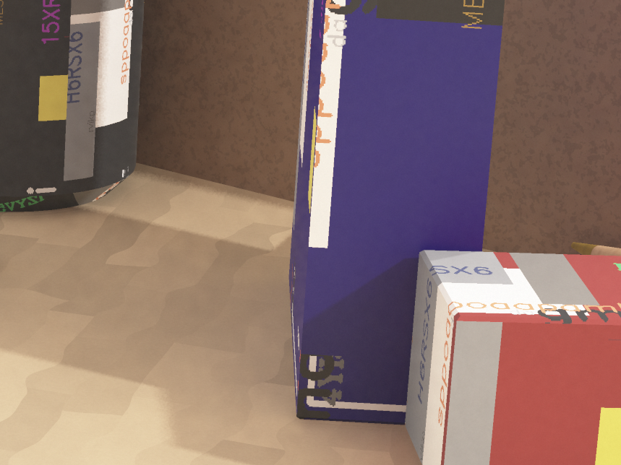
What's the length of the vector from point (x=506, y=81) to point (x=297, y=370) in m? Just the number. 0.14
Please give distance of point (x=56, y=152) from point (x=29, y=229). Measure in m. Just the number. 0.022
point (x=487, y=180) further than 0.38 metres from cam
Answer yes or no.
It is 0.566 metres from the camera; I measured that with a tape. Yes
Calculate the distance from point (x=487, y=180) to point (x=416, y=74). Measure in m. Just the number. 0.029
